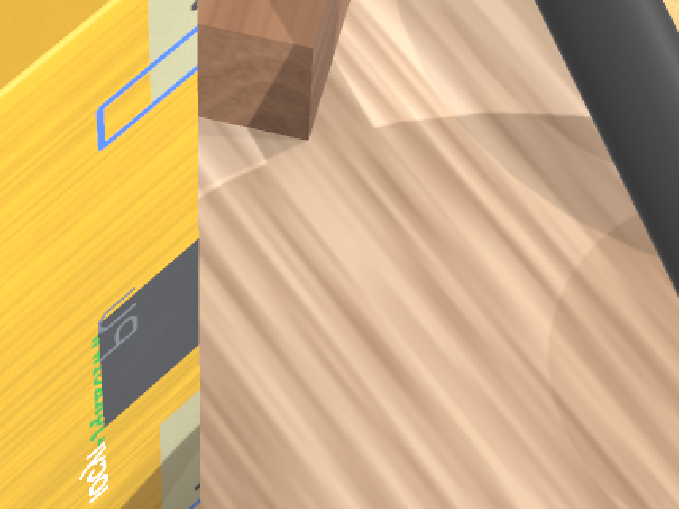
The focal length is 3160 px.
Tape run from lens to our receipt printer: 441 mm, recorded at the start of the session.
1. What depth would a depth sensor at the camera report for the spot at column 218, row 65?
Roughly 727 mm.
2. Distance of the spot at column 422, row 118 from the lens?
Roughly 749 mm.
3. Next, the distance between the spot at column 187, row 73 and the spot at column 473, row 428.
Roughly 181 mm.
